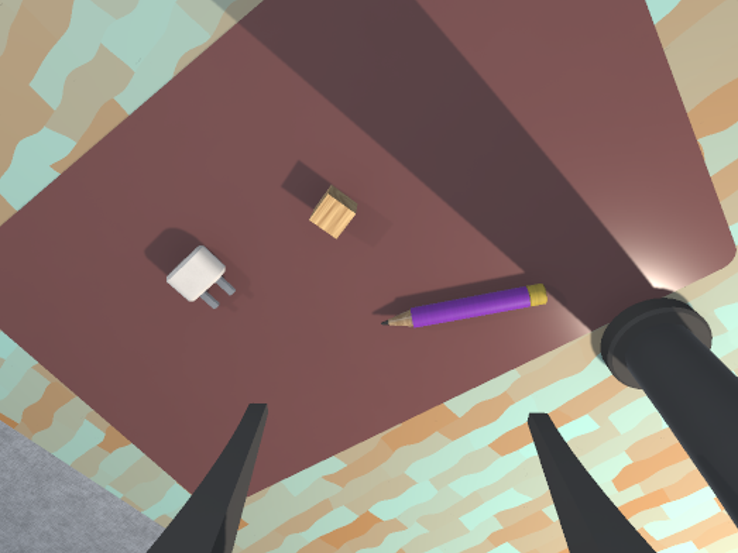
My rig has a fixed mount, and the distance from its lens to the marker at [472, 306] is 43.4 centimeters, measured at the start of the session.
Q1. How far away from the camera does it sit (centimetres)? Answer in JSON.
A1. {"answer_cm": 43.4}

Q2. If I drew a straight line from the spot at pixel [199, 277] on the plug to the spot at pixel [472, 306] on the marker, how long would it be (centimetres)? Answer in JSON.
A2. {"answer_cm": 23.7}

